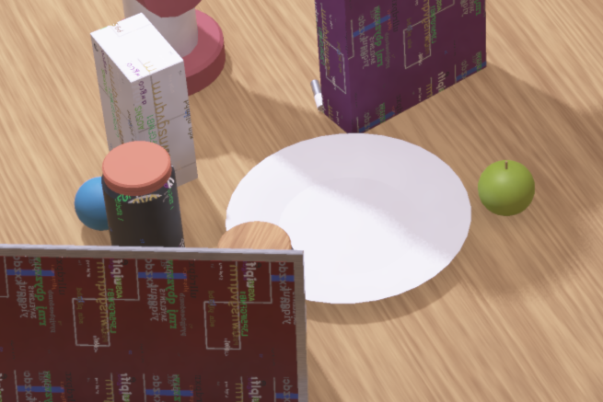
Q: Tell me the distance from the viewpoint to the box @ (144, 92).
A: about 2.45 meters
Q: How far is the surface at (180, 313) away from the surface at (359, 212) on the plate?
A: about 0.35 meters
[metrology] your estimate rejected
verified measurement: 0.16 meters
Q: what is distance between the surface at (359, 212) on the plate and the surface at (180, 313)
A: 0.16 meters
